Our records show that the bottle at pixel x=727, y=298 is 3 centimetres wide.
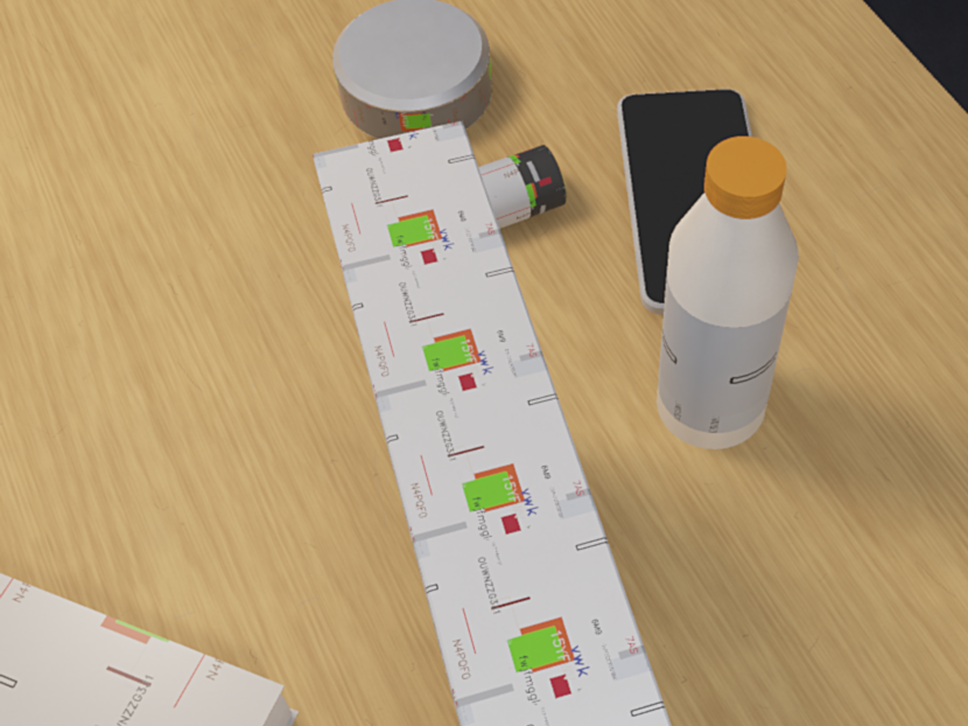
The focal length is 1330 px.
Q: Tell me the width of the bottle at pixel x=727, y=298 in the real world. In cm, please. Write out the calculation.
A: Actual size = 3.0 cm (your figure)
There's nothing to calculate: the width is 3.0 cm.
